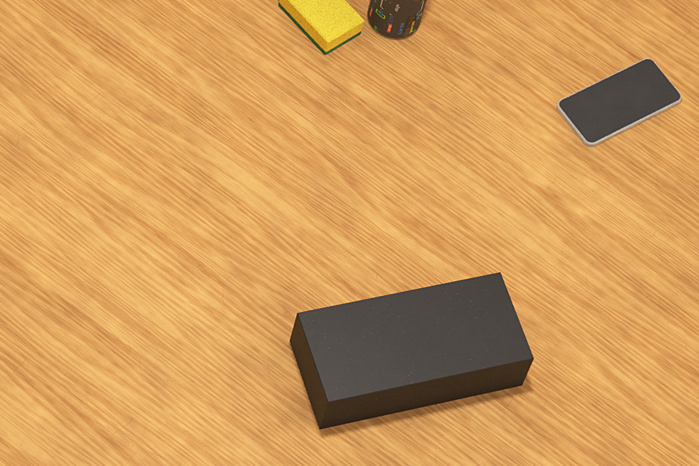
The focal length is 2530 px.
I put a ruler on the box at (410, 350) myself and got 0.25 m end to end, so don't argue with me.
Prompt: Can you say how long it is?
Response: 0.25 m end to end.

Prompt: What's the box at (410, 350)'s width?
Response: 0.13 m wide.

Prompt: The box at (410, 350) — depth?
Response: That's 2.76 m.

